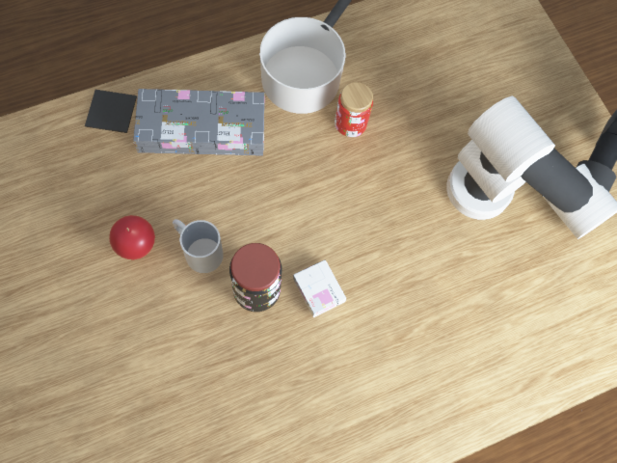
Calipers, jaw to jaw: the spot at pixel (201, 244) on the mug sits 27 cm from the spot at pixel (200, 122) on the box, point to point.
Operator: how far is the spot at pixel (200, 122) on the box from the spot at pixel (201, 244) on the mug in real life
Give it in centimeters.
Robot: 27
